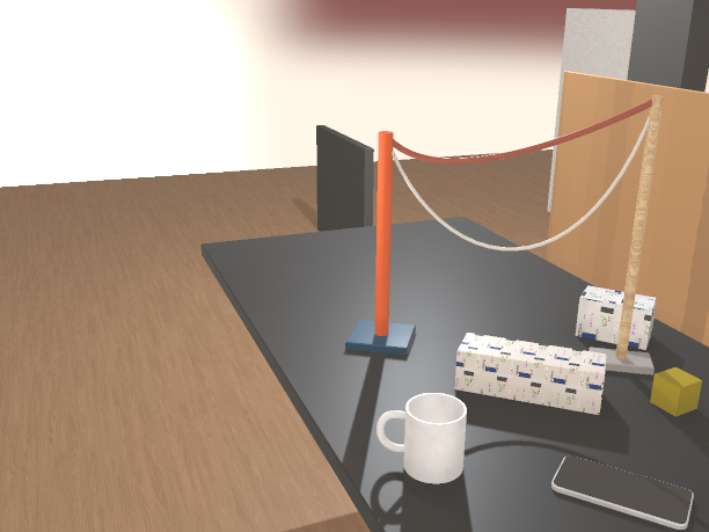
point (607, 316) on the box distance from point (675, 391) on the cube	9.6 inches
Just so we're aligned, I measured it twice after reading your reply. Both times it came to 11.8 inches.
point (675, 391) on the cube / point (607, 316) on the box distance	11.8 inches
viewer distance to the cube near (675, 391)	50.6 inches
